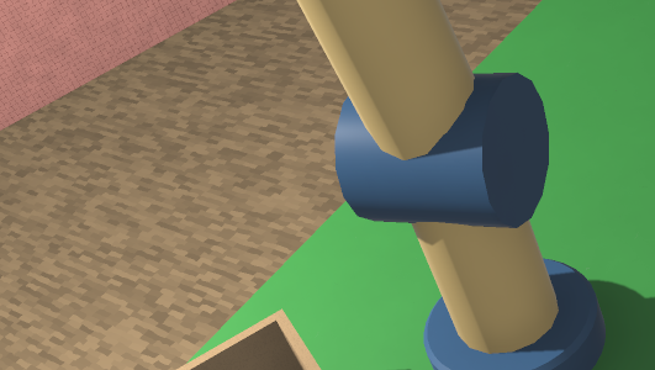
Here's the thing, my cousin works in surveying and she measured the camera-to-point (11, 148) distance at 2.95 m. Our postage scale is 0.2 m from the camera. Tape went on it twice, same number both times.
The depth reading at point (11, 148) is 2.95 m.
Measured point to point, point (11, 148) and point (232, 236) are 0.83 m apart.
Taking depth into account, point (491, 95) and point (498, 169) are 0.04 m apart.
